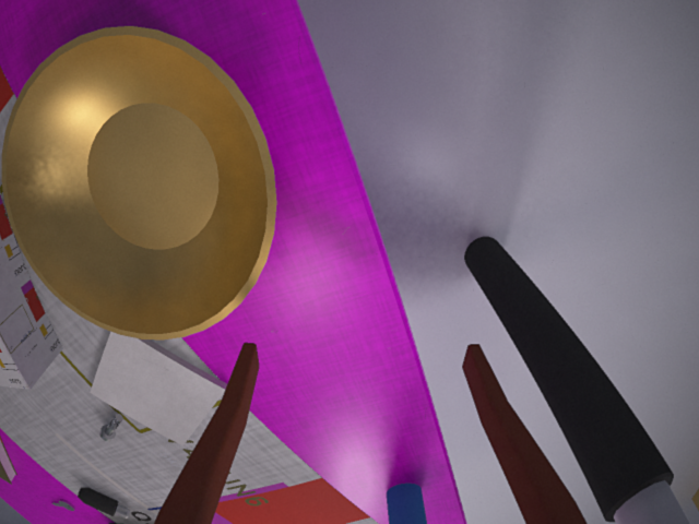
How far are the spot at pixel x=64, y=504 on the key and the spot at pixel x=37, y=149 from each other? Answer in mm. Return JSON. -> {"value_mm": 399}
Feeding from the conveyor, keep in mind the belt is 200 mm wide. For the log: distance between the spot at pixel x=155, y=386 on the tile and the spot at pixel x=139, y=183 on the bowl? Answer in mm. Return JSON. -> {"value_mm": 118}
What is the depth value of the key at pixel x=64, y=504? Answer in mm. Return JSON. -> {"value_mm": 288}
